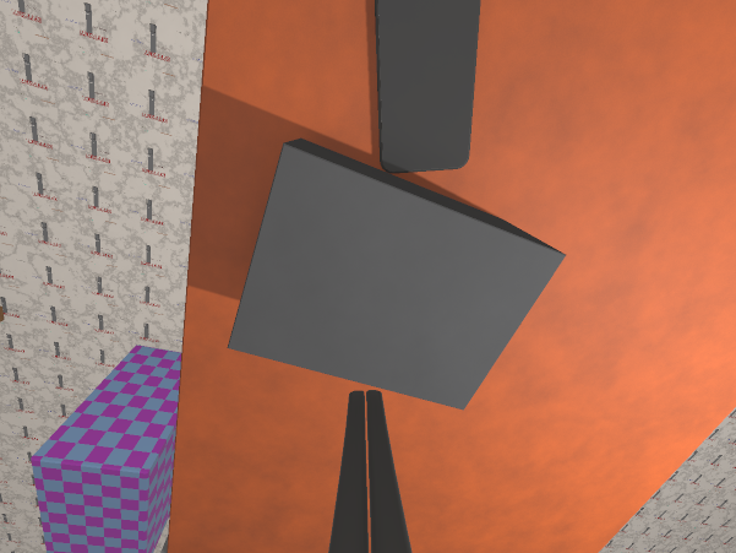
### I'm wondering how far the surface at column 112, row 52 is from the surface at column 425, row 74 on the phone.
Roughly 121.1 centimetres in a straight line.

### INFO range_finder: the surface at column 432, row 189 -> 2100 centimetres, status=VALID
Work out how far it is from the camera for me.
Roughly 30.6 centimetres. The 2100 centimetres figure must have the wrong number or unit.

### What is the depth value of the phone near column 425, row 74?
The camera is 26.1 centimetres from the phone near column 425, row 74.

